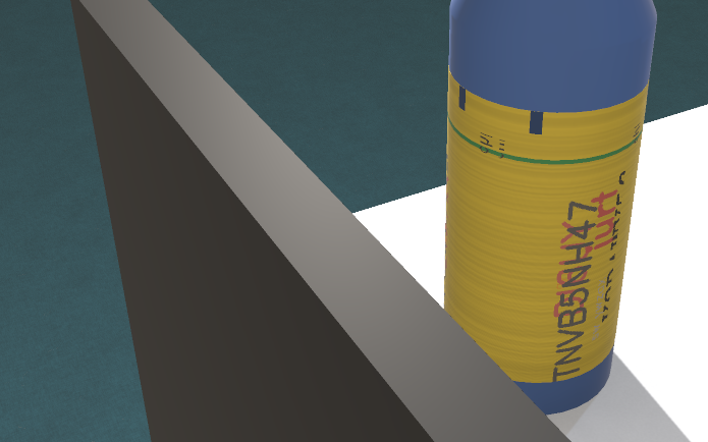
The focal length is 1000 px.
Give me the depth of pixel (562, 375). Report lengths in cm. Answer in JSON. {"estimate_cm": 33.6}
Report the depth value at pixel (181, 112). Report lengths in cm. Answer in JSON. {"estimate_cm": 27.6}
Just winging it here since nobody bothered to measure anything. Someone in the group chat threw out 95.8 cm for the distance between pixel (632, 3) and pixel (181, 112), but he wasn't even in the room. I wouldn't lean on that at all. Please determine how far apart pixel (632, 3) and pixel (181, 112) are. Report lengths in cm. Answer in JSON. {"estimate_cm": 12.8}
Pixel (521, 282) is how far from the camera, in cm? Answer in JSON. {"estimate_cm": 31.5}
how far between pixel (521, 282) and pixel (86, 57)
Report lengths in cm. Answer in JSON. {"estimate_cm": 17.4}
